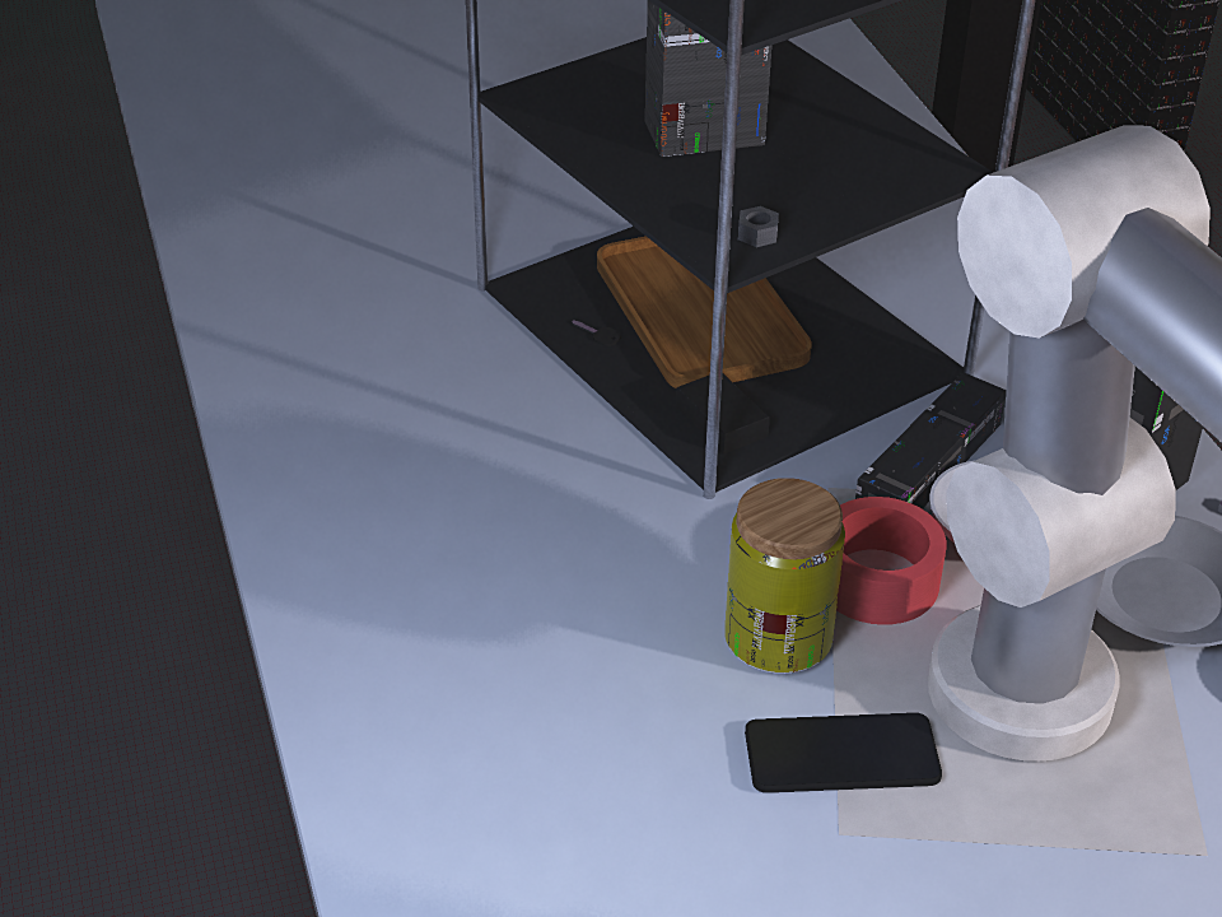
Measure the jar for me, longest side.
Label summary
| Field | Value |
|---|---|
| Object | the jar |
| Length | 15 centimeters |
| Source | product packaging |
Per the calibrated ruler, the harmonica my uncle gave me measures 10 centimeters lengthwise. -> 15 centimeters.
